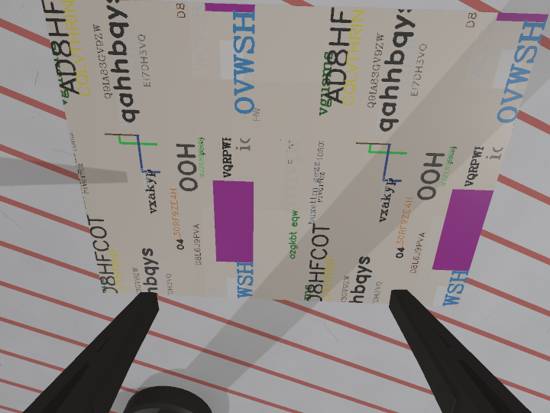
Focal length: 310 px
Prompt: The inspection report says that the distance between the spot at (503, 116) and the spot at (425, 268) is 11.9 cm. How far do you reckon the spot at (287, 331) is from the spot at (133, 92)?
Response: 22.2 cm.

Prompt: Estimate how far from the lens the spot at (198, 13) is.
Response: 18.2 cm.

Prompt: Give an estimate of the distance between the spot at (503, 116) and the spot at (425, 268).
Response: 11.9 cm.

